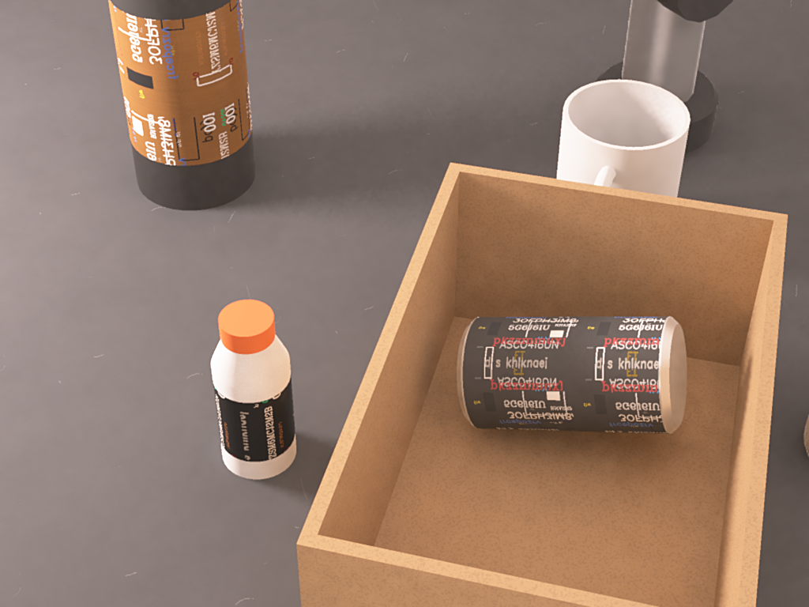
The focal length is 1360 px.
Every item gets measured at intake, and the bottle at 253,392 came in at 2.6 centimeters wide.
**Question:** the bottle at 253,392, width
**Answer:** 2.6 centimeters

